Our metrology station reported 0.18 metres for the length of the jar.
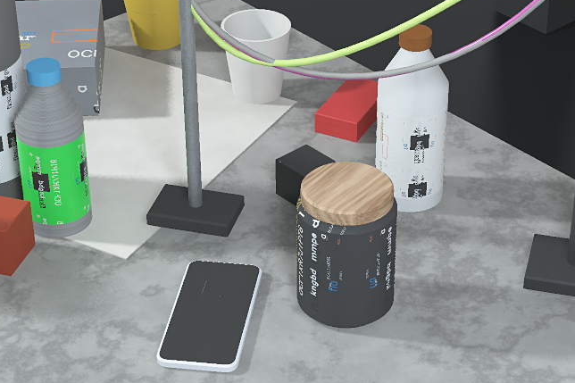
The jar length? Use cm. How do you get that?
True size ≈ 18.0 cm (your figure)
There's nothing to calculate: the length is 18.0 cm.
